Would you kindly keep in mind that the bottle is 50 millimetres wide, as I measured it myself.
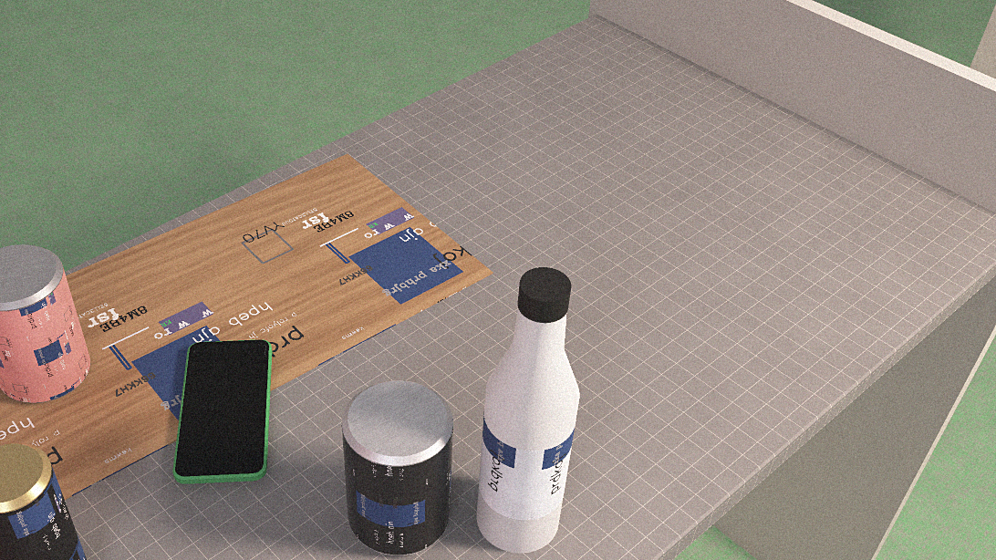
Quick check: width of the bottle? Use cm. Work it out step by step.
Physical span = 5.0 cm (from the question)
No estimate is needed, so the answer is 5.0 cm.
